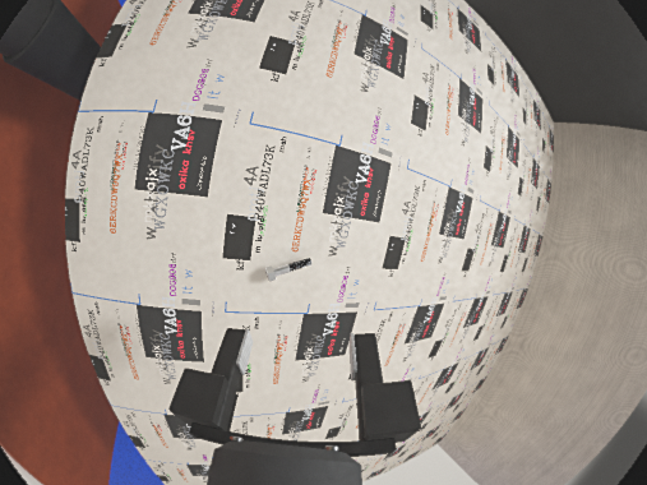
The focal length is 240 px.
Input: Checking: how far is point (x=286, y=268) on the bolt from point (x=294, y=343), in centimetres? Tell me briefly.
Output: Around 9.6 centimeters, point to point.
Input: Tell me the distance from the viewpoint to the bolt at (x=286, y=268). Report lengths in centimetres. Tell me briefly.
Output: Around 20.9 centimeters.
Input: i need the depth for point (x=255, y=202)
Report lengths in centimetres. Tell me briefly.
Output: Somewhere near 19.3 centimeters.
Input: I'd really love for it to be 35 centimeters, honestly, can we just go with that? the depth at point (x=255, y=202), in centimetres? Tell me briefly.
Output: 19.3 centimeters or so.
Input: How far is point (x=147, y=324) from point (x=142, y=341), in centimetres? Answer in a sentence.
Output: They're about 2.4 centimeters apart.
